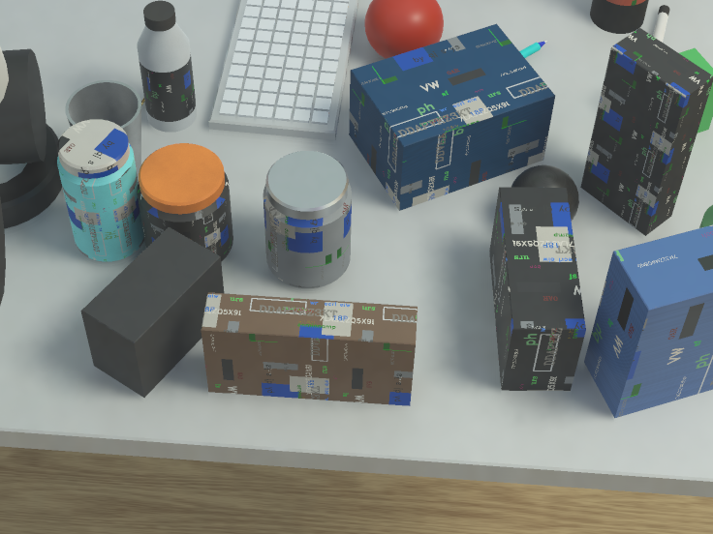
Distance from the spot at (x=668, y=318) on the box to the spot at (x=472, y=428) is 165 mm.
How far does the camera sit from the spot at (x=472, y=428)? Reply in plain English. Measured from the camera, the spot at (x=472, y=428) is 949 mm away.
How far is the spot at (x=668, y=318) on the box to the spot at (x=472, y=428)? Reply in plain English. The Euclidean distance from the spot at (x=668, y=318) on the box to the spot at (x=472, y=428) measures 165 mm.
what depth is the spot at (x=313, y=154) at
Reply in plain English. The spot at (x=313, y=154) sits 987 mm from the camera.
